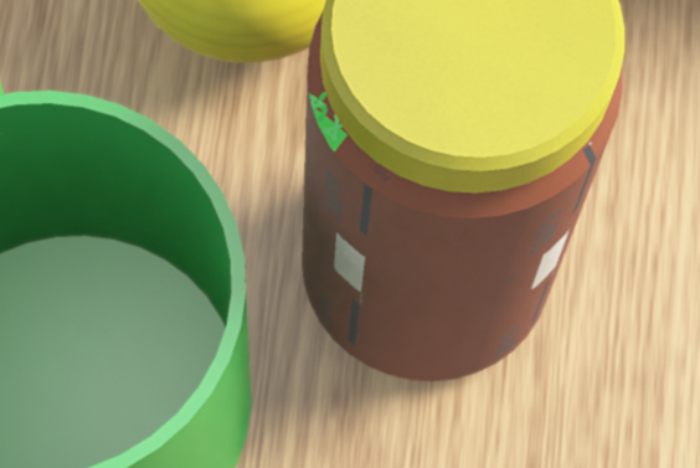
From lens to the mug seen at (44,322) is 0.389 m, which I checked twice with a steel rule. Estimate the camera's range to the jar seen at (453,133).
roughly 0.293 m
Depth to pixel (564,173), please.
roughly 0.306 m
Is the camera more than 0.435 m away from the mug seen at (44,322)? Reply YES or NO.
NO
